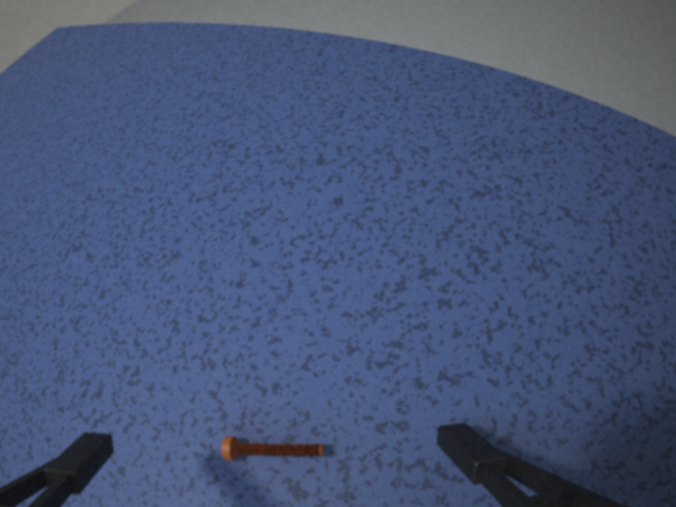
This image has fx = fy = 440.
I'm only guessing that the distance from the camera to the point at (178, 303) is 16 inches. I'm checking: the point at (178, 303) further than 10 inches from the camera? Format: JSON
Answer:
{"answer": false}
